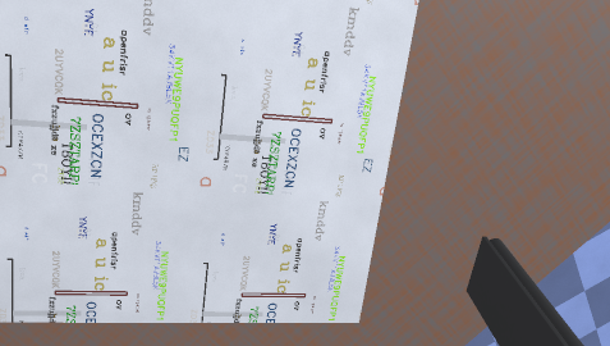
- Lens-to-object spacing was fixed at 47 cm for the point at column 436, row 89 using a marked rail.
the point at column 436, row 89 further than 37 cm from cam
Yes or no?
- yes
